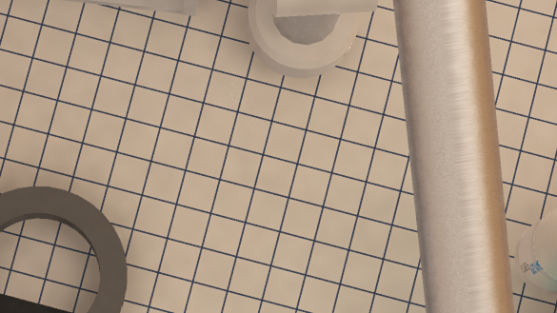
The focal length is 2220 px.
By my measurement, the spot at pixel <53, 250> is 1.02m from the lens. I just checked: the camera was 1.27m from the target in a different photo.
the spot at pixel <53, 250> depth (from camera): 1.02m.
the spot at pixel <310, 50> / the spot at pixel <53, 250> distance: 0.15m.
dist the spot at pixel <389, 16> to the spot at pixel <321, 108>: 0.06m.
